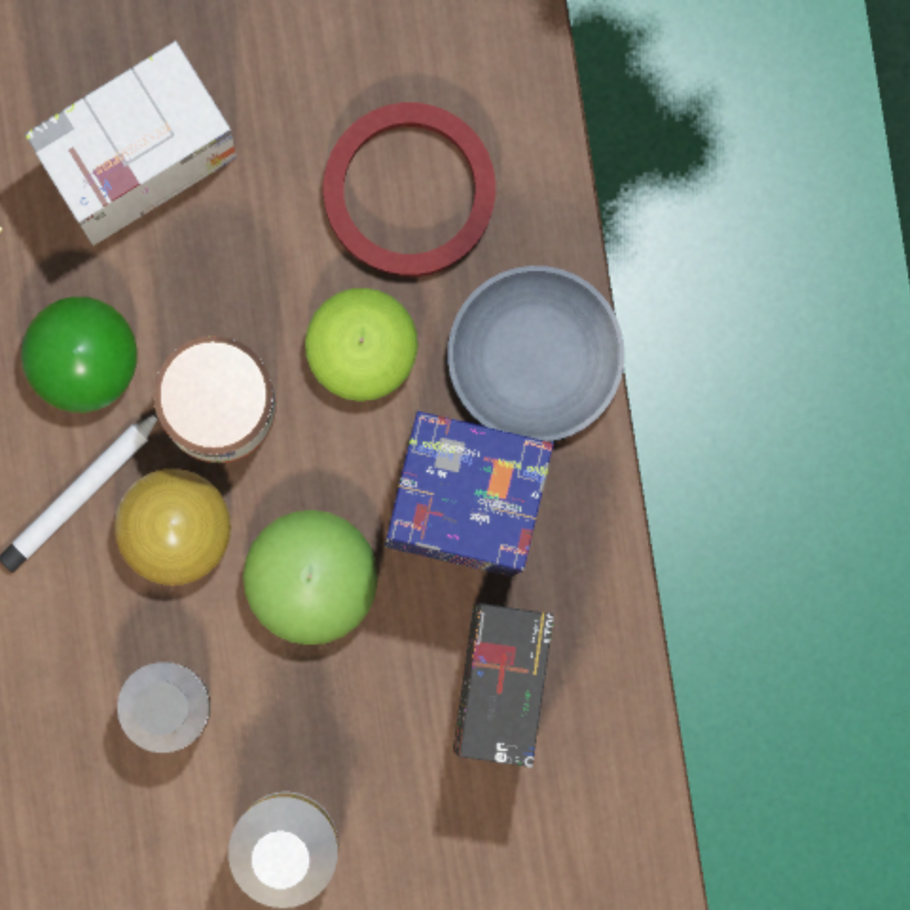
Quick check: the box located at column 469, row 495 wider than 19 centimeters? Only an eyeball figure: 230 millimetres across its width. No
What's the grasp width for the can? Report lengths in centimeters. Approx. 6 centimeters
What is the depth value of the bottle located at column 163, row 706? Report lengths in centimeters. Approx. 273 centimeters
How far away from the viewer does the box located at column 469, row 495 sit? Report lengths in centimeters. Approx. 264 centimeters
